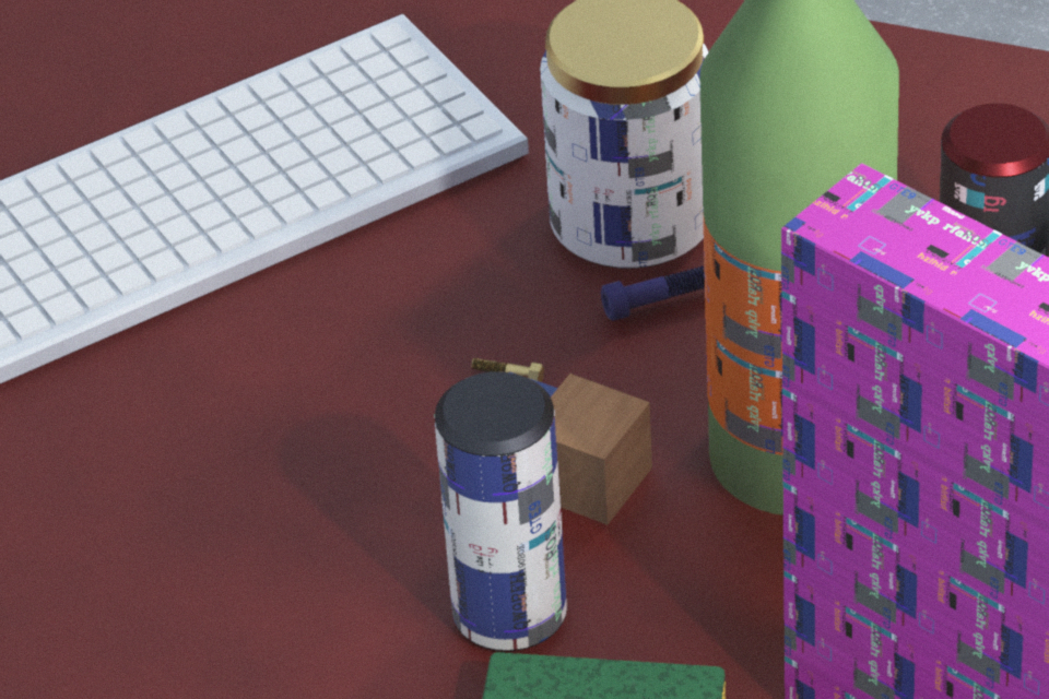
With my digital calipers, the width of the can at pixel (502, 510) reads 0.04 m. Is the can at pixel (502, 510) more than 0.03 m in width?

yes

